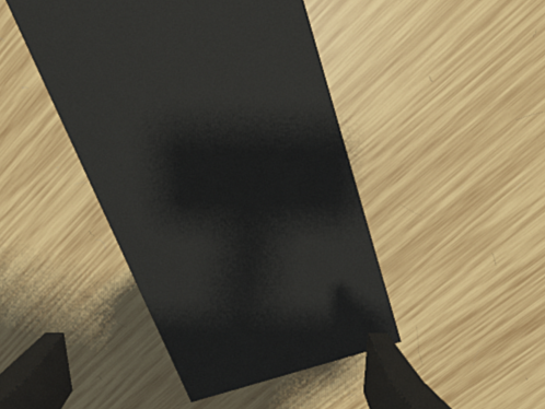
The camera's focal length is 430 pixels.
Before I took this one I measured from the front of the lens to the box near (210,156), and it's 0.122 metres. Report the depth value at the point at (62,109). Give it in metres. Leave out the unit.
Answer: 0.117
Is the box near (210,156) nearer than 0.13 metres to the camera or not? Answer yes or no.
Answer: yes
